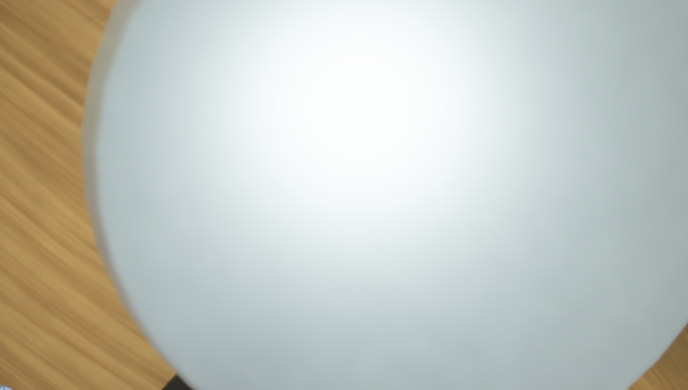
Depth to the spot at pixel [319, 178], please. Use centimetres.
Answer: 3.8 cm.
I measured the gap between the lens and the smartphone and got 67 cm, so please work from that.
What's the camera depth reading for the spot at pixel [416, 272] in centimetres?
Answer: 4.1 cm.
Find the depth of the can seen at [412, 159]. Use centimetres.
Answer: 3.8 cm.
